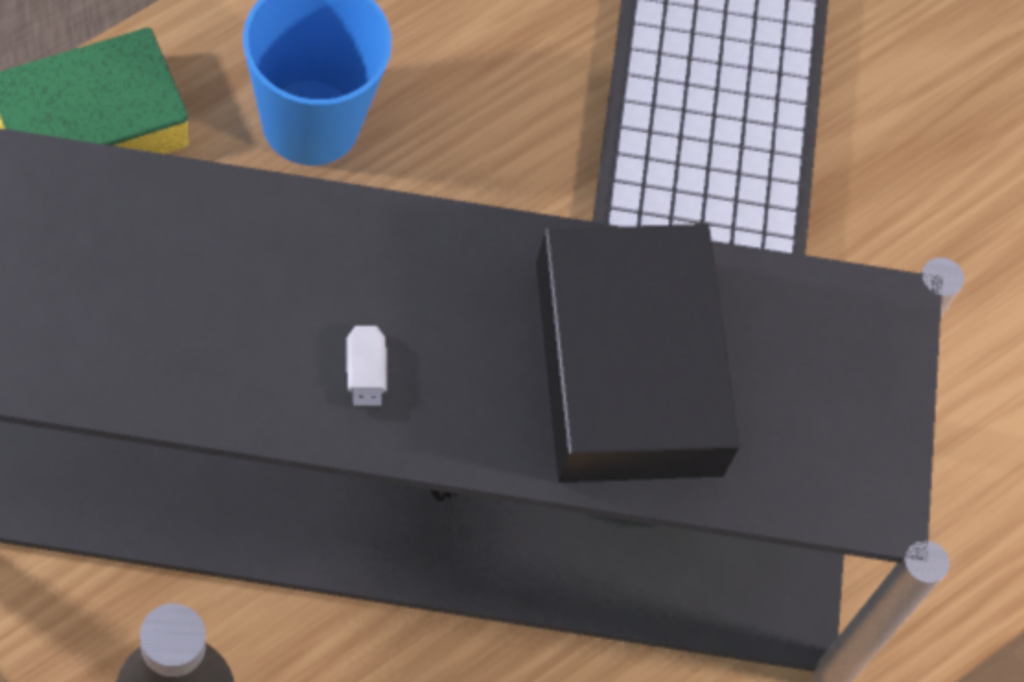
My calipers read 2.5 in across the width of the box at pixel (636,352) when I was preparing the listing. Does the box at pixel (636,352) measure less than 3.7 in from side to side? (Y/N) Y.
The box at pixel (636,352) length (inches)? 3.6 in.
